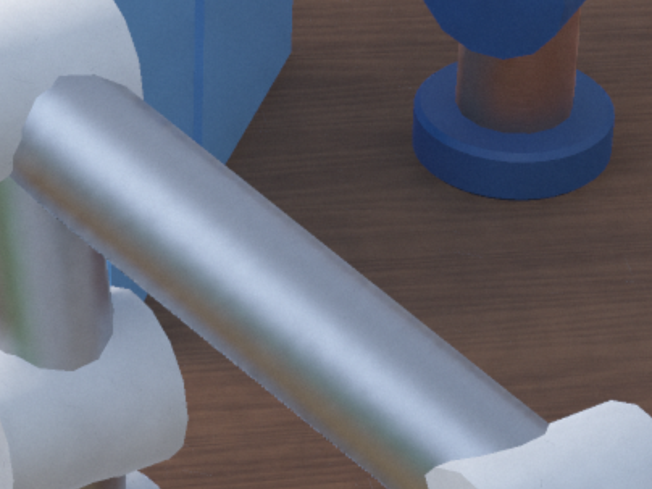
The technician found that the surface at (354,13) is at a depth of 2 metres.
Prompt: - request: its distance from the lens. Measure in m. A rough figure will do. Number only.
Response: 2

